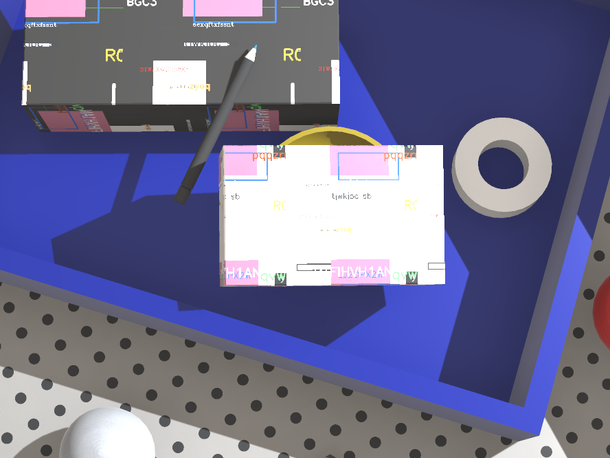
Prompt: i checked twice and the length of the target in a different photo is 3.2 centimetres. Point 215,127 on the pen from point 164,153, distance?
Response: They're about 7.1 centimetres apart.

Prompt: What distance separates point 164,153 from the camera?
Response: 89.7 centimetres from the camera.

